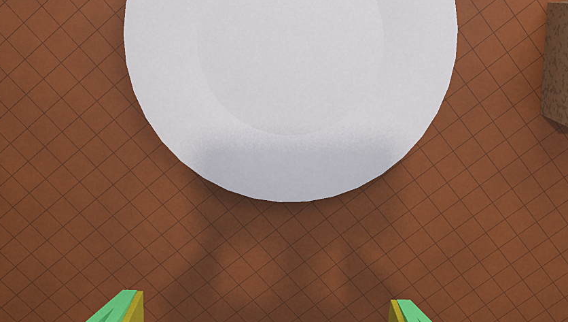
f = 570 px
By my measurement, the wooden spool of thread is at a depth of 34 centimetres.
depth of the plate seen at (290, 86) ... 43.4 centimetres.
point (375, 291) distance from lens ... 49 centimetres.
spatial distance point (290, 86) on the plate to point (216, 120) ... 6.2 centimetres.
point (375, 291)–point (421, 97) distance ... 17.3 centimetres.
